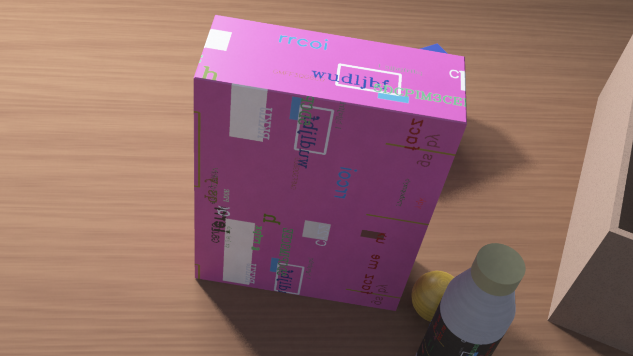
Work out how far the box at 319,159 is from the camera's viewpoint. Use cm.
46.6
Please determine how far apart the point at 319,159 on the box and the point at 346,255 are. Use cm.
10.1
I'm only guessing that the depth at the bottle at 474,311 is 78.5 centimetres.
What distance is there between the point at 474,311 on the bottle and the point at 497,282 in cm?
3.1
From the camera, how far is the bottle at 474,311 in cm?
46.1
